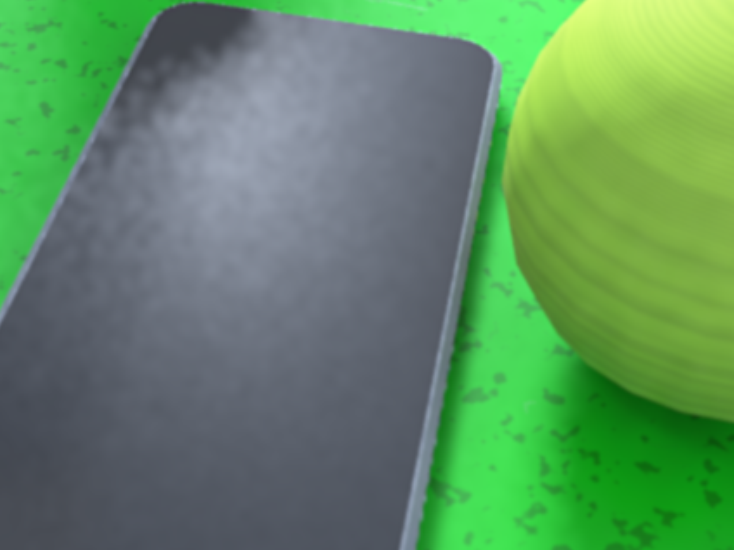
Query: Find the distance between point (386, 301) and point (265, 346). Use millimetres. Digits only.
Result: 23
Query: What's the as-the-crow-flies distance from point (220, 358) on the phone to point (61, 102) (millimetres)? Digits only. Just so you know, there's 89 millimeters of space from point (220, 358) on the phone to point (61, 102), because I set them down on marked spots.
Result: 89
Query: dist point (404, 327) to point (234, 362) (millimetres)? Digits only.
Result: 30
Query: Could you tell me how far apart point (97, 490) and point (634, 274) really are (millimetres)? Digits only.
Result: 86
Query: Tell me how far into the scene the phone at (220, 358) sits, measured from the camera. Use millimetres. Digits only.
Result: 237
